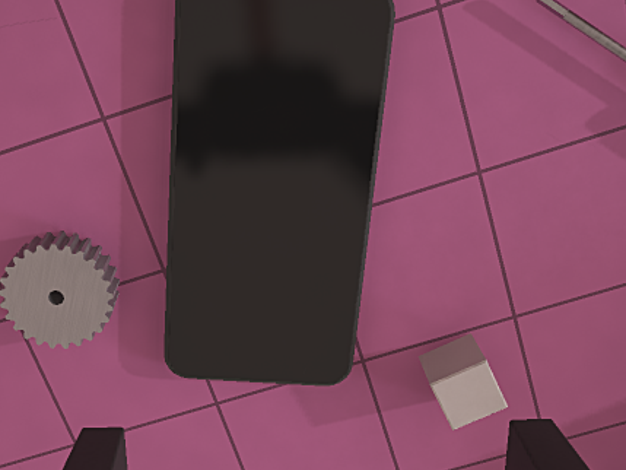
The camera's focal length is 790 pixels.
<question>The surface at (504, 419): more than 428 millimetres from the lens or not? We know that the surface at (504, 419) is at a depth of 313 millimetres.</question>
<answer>no</answer>
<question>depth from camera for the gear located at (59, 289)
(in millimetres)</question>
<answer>266 millimetres</answer>
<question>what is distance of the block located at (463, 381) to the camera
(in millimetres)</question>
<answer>281 millimetres</answer>
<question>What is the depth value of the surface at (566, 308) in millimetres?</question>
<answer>298 millimetres</answer>
